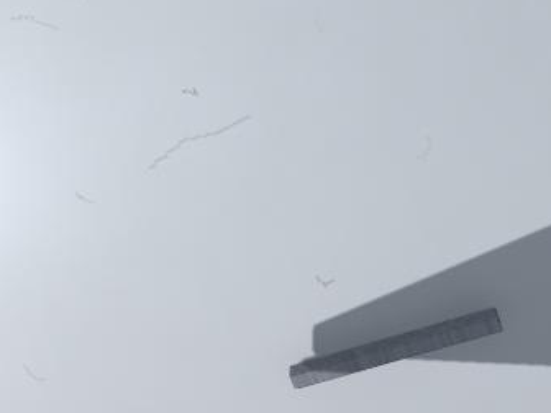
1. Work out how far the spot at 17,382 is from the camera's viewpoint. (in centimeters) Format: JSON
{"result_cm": 19.4}
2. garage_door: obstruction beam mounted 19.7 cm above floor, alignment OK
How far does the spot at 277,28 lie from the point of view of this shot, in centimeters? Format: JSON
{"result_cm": 15.4}
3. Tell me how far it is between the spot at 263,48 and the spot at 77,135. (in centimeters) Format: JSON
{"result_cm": 4.9}
